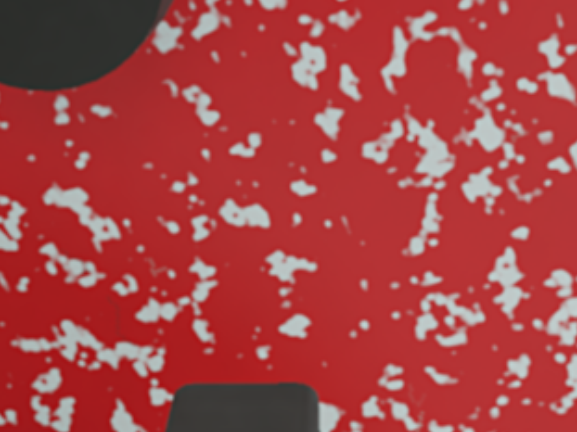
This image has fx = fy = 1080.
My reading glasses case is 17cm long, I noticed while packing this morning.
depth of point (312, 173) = 17cm
